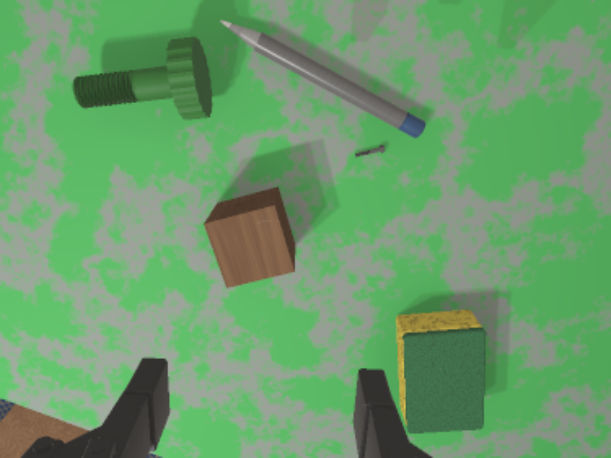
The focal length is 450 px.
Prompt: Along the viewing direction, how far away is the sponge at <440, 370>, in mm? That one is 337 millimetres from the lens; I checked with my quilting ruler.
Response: 337 millimetres from the camera.

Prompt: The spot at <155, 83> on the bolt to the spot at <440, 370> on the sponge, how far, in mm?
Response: Straight line: 279 millimetres.

